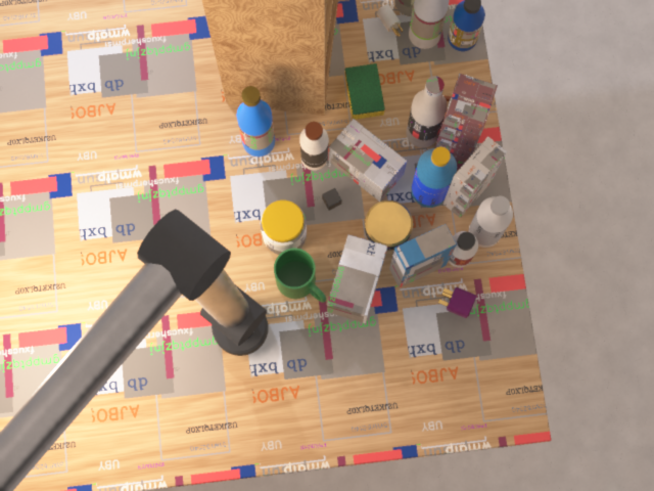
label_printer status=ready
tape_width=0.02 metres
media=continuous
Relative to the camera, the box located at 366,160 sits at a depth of 1.9 metres.
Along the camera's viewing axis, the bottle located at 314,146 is 1.87 metres out.
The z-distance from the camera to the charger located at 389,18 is 2.02 metres.
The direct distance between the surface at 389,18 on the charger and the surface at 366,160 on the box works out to 0.3 metres.
